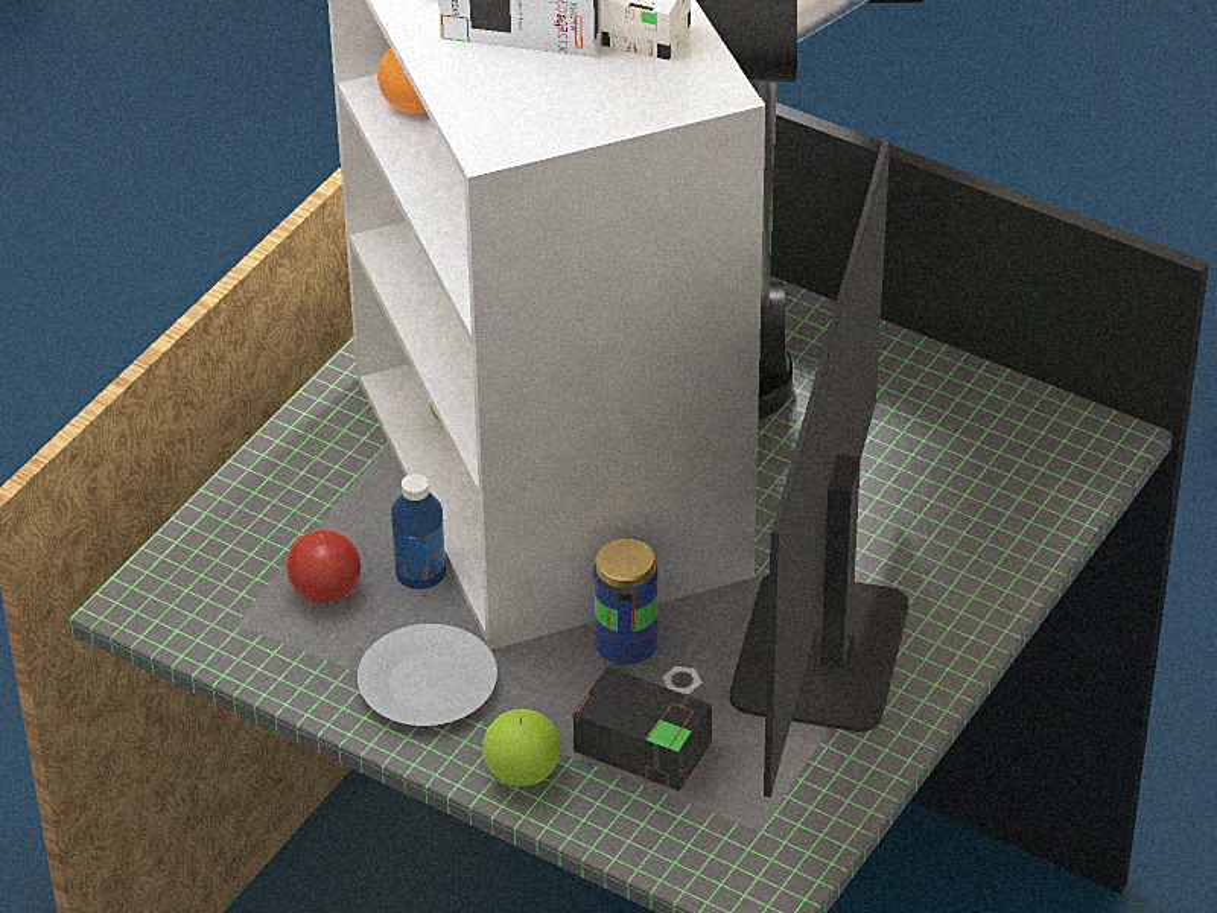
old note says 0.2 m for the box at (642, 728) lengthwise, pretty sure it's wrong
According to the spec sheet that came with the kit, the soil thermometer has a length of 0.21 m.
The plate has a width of 0.15 m.
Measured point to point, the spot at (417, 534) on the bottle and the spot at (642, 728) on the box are 0.37 m apart.
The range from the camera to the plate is 4.11 m.
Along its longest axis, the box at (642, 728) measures 0.14 m.
